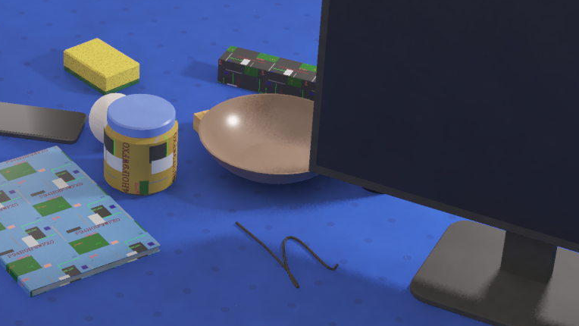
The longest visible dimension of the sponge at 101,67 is 10 cm.
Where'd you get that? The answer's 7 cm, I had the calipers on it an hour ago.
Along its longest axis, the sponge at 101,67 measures 7 cm.
